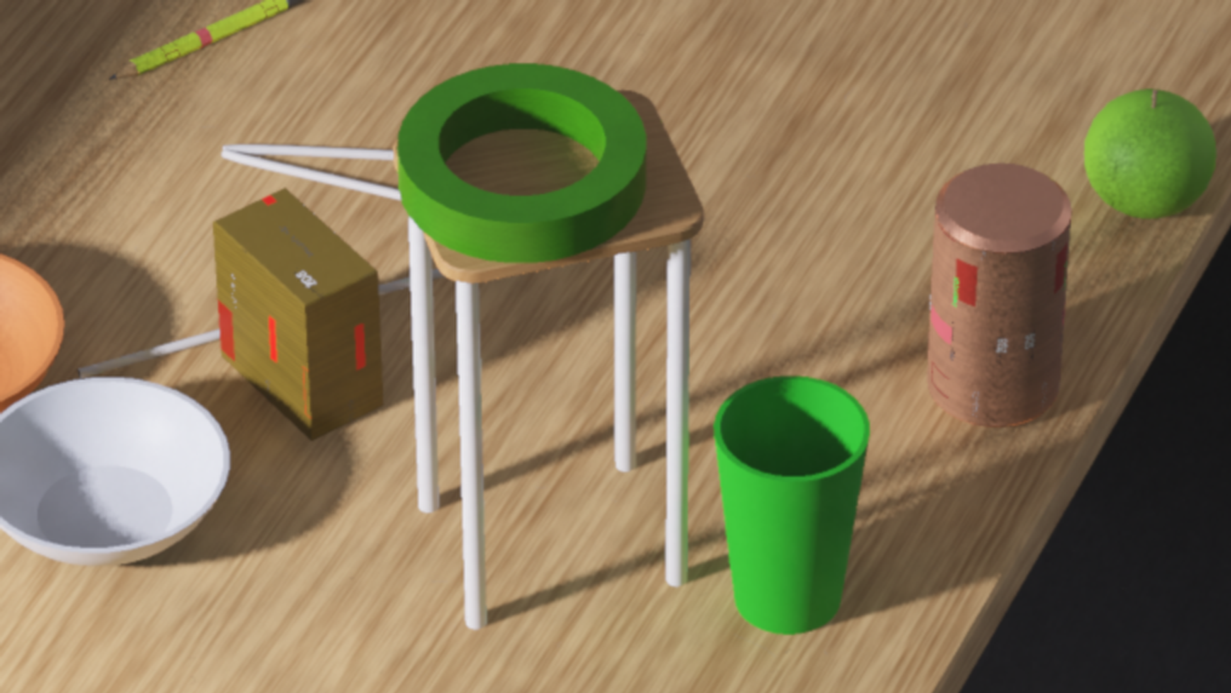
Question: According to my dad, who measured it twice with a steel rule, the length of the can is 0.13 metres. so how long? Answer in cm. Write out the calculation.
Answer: Actual size ~ 13.0 cm (from the question)
Answer: 13.0 cm
